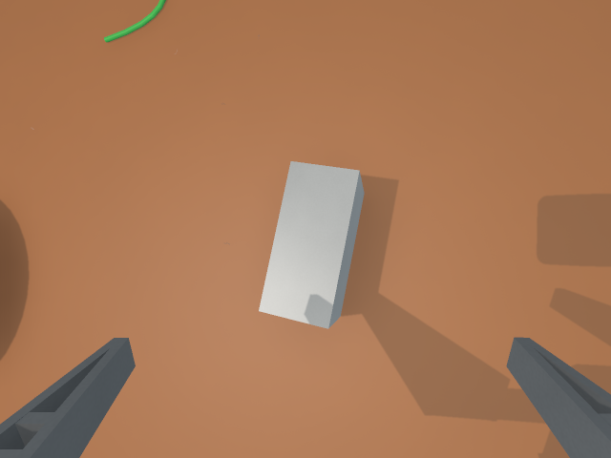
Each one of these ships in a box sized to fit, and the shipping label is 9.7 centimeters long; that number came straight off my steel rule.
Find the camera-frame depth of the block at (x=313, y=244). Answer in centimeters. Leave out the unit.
17.4

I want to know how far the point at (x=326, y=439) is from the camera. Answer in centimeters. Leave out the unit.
20.8

